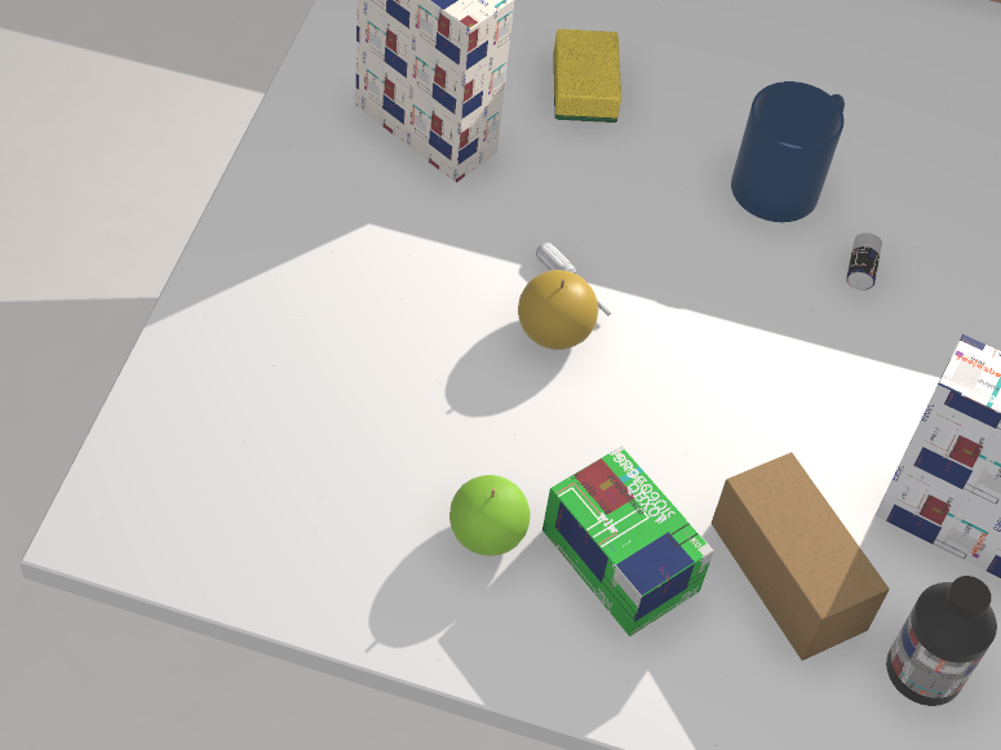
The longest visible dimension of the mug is 13cm.
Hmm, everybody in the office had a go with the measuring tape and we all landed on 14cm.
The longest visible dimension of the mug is 14cm.
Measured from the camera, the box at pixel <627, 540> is 143cm away.
